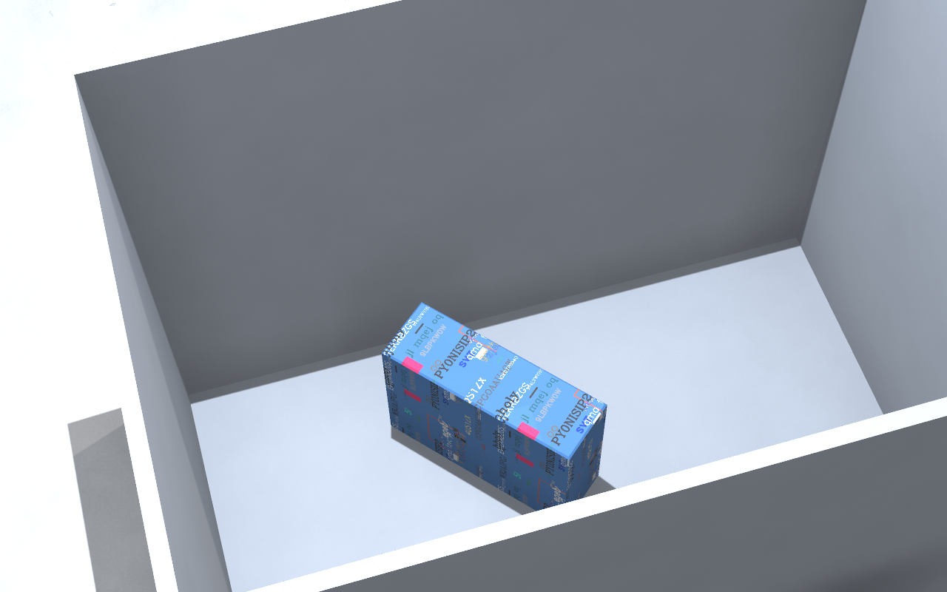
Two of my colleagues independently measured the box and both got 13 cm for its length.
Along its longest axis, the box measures 13 cm.
